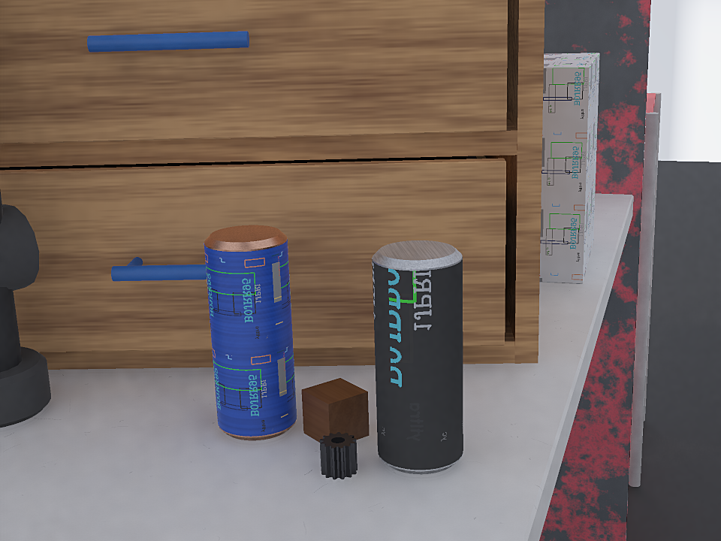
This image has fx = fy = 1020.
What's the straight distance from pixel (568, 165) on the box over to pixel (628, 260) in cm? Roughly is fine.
47 cm
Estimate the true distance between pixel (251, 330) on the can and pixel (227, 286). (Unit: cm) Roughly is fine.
3 cm
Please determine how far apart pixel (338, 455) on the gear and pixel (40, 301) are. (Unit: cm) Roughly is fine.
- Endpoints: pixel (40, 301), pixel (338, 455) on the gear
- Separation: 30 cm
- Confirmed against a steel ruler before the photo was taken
30 cm
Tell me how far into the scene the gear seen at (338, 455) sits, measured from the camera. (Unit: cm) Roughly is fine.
62 cm
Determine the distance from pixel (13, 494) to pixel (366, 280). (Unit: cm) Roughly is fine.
29 cm
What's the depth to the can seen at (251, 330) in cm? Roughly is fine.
65 cm
